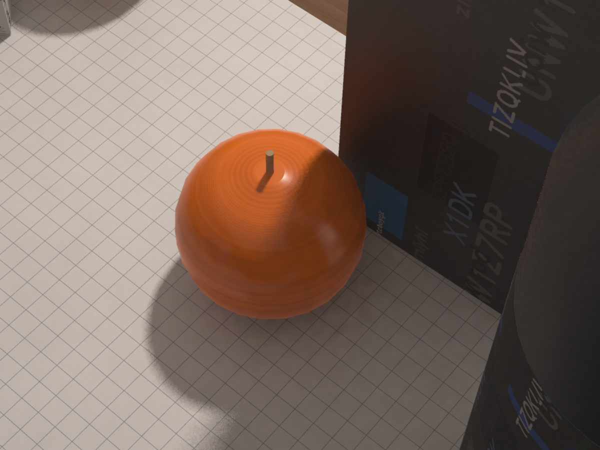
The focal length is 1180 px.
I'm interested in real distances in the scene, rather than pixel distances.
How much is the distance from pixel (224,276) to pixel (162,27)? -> Around 154 mm
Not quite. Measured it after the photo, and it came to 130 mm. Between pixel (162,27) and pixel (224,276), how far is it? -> 130 mm
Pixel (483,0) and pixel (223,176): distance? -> Around 91 mm
